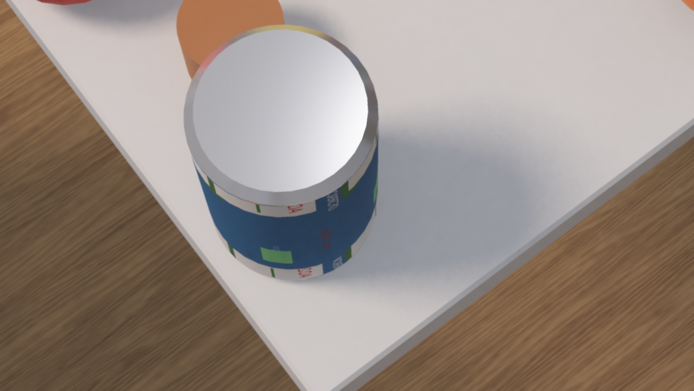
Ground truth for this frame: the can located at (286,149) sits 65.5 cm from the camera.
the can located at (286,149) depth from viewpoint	65.5 cm.
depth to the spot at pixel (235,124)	65.9 cm.
